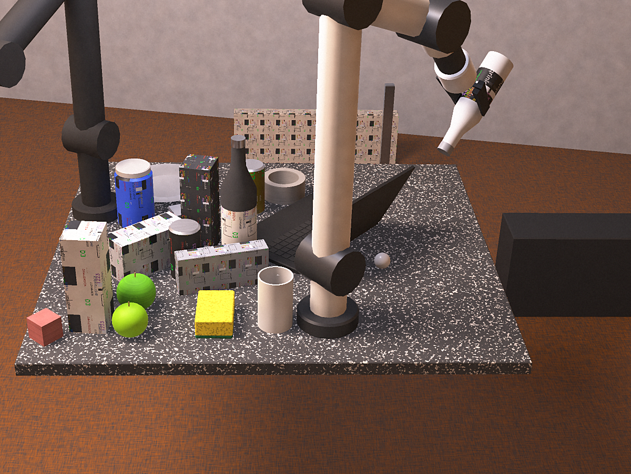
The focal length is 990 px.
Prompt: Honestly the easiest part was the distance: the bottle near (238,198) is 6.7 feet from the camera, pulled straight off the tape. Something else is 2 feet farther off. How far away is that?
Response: 8.7 feet.

